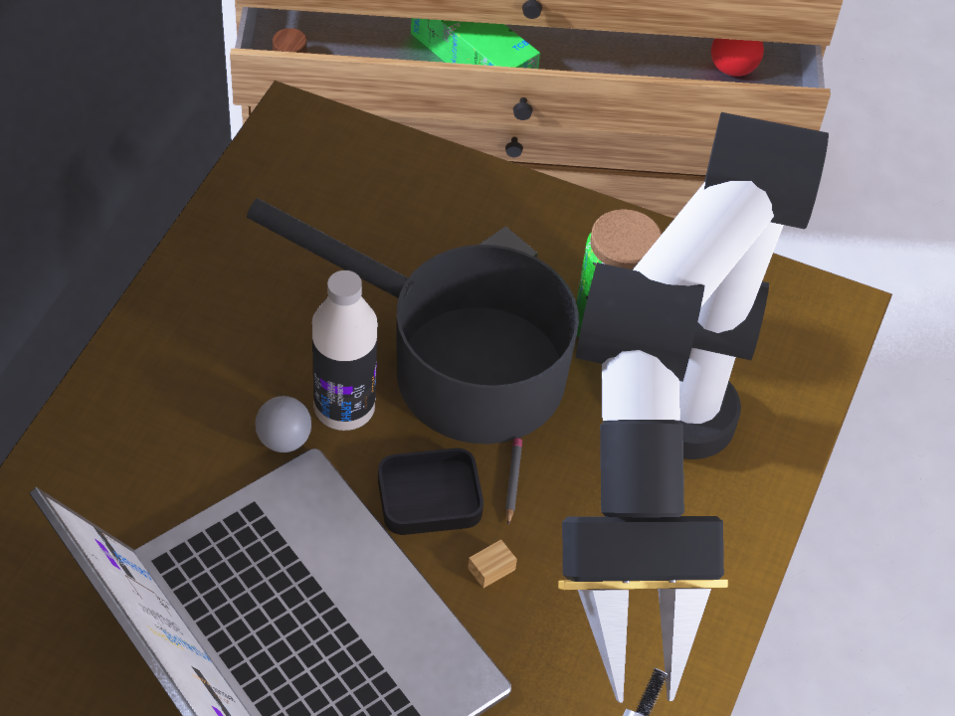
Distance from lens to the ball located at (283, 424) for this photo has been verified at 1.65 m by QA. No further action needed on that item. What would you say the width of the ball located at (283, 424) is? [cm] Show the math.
Distance from the camera = 165.0 cm (given)
Edge pixels: (256, 424), (310, 424)
Size in the image = 310 - 256 = 54 px
Focal length ≈ 1770 px
Real size = distance from the camera × size in the image / focal length = 165.0 × 54 / 1770 = 5.0 cm
